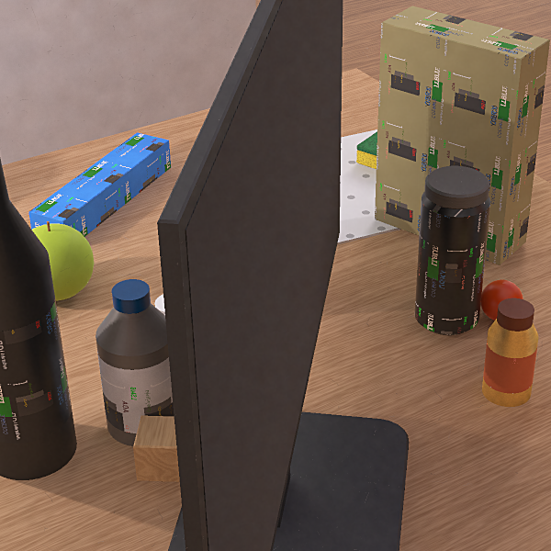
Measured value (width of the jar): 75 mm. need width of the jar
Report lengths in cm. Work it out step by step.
True span ≈ 7.5 cm (as stated)
So the width is 7.5 cm.
